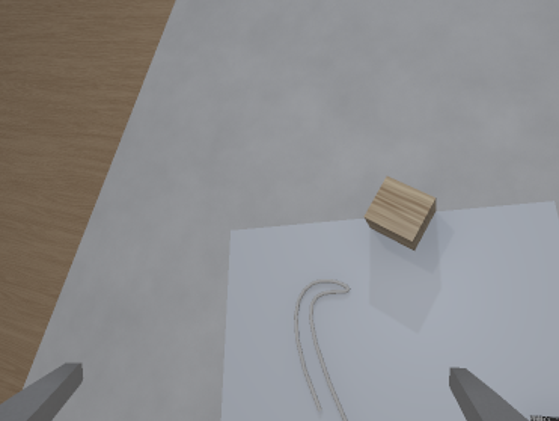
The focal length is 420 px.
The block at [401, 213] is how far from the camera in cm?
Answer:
33.8
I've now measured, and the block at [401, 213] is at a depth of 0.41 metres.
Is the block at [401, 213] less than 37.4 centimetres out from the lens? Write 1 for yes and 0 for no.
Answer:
0
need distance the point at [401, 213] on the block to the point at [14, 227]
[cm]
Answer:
202.1
